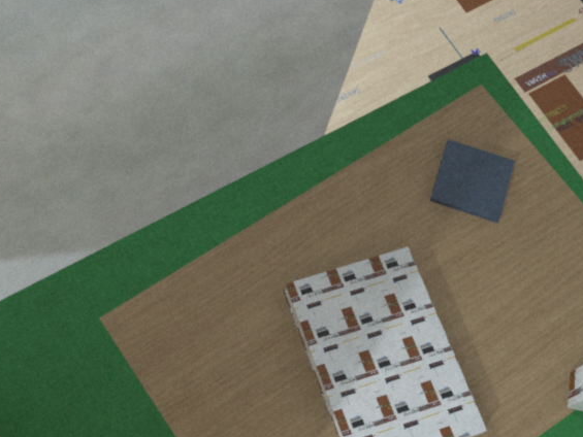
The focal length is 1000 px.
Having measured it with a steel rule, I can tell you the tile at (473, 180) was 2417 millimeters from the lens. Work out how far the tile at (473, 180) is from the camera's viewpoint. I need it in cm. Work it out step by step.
Distance from the camera ≈ 241.7 cm (as stated)
So the depth is 241.7 cm.
